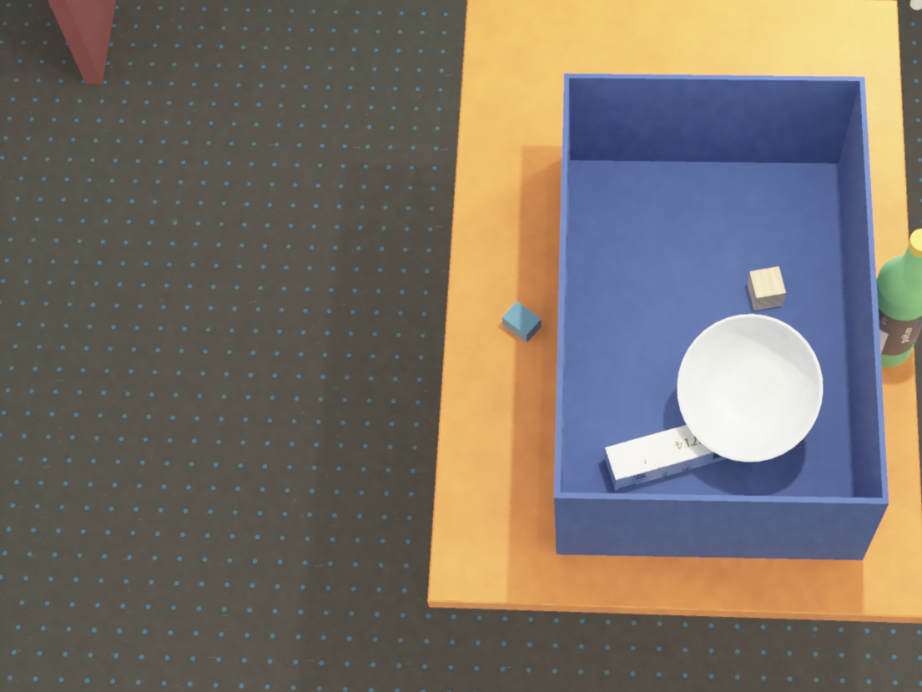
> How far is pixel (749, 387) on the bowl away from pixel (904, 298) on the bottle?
~0.24 m
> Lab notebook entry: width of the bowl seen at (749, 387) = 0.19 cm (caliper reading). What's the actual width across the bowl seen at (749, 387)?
Roughly 0.19 m. The 0.19 cm figure must have the wrong number or unit.
